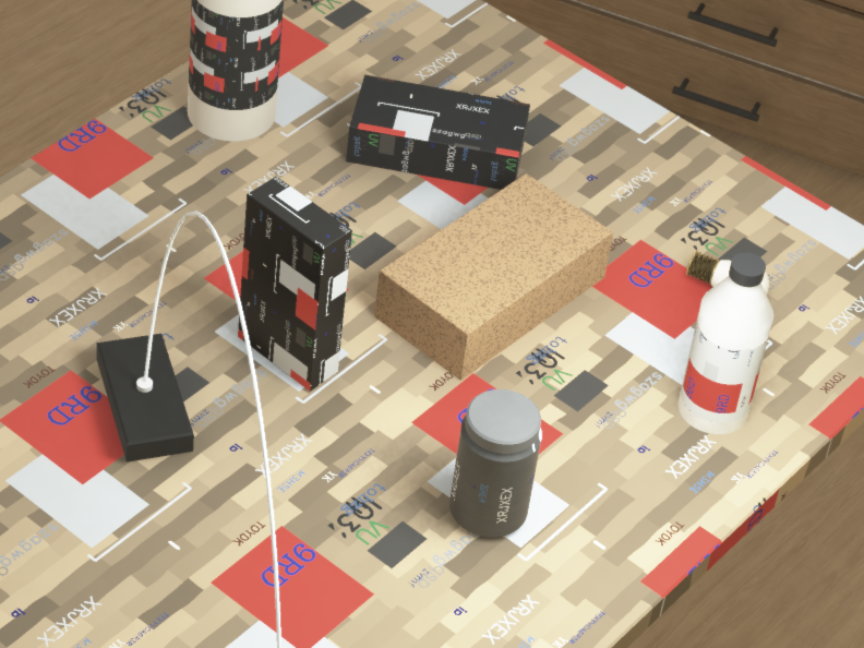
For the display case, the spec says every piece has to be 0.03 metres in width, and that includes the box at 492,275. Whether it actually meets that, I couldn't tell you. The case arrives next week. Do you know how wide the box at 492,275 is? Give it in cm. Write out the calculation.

Distance from the camera ≈ 236.0 cm
Opposite edges: (455, 220), (532, 328)
Span in pixels = √((532 − 455)² + (328 − 220)²) = 133 px
Focal length ≈ 2560 px
Physical span = distance from the camera × span in pixels ÷ focal length = 236.0 × 133 ÷ 2560 = 12.3 cm
